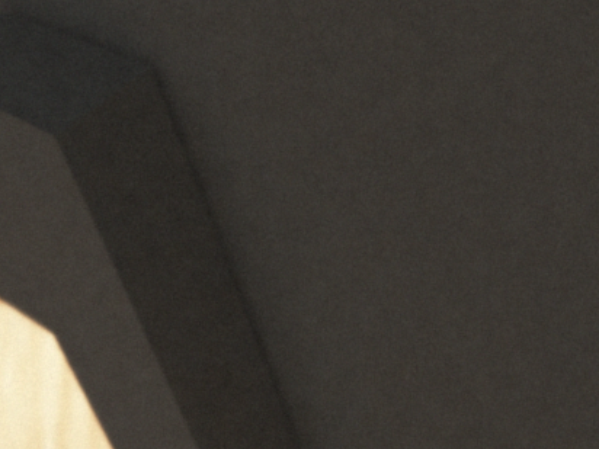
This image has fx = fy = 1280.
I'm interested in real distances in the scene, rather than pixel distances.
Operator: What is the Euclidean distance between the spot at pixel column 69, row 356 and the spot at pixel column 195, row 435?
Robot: Estimated: 2in.
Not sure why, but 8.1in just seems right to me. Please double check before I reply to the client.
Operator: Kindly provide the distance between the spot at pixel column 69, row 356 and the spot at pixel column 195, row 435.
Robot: Straight line: 2in.
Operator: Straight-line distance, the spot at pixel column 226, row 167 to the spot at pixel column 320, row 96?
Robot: They're about 1.9in apart.
